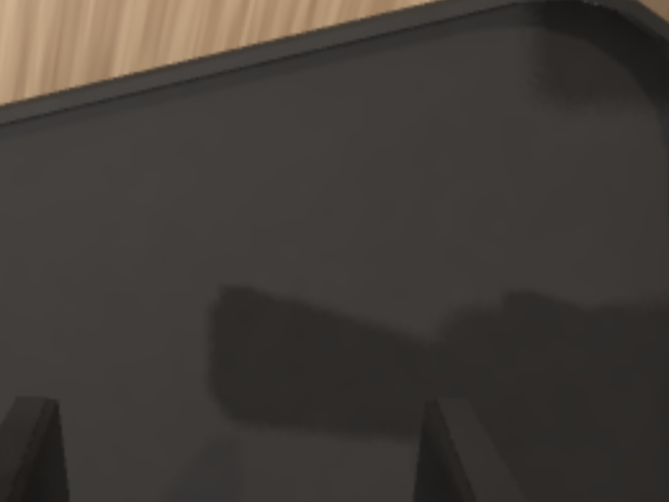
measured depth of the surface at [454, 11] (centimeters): 15.3
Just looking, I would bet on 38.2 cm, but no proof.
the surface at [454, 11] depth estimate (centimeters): 15.3
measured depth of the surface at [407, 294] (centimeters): 18.7
